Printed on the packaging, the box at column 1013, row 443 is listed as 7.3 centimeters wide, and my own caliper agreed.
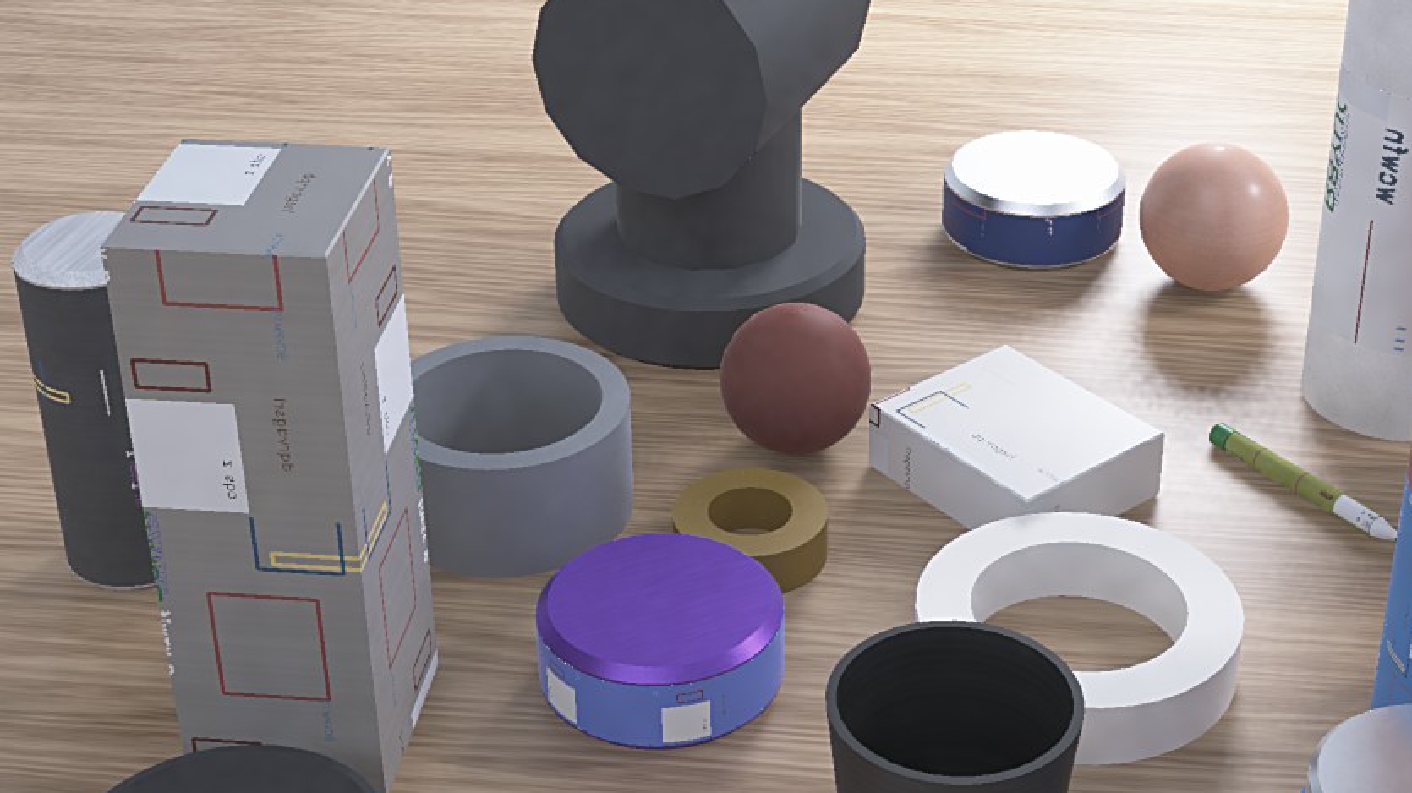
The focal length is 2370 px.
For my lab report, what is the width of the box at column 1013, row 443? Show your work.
True span = 7.3 cm (from the question)
Answer: 7.3 cm
